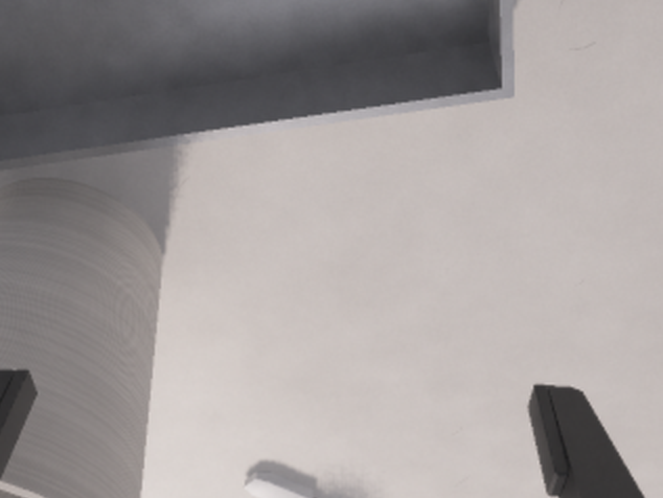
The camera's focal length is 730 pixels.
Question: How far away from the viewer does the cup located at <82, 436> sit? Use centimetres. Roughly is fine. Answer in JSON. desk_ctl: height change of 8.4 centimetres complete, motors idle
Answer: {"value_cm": 16}

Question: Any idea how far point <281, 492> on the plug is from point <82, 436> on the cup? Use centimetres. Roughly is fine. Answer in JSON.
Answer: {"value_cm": 19}

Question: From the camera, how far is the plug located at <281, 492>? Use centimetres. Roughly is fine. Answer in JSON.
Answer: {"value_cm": 33}

